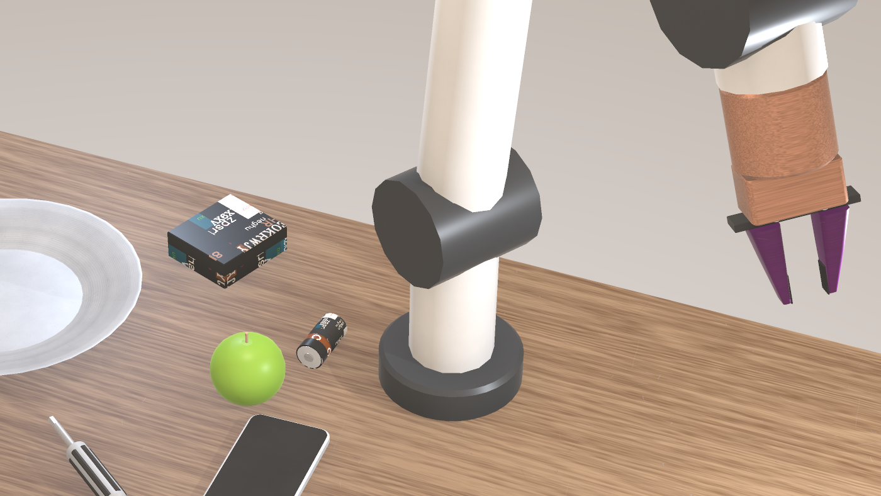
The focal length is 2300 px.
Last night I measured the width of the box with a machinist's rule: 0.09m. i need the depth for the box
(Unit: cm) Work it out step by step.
Actual size: about 9.0 cm (from the question)
Endpoints: (187, 266), (267, 215)
Size in pixels = sqrt((267 - 187)^2 + (266 - 215)^2) = 95 px
Depth = focal length * actual size / size in pixels = 2300 * 9.0 / 95 = 217.9 cm
